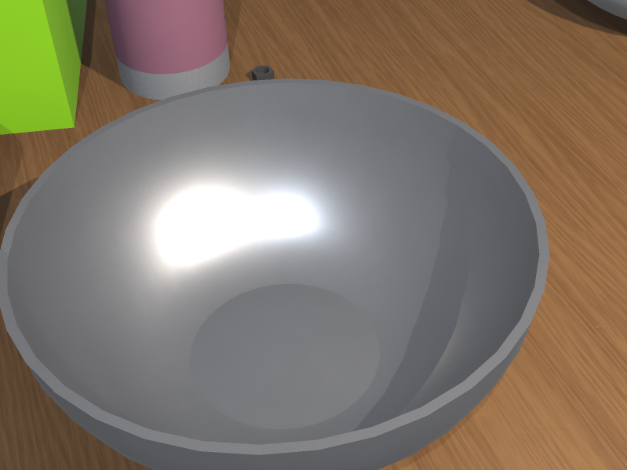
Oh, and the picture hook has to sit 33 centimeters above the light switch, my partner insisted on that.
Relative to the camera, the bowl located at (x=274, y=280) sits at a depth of 35.3 centimeters.
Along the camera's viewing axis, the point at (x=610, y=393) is 31.3 centimeters out.
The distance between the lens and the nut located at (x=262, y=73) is 46.8 centimeters.
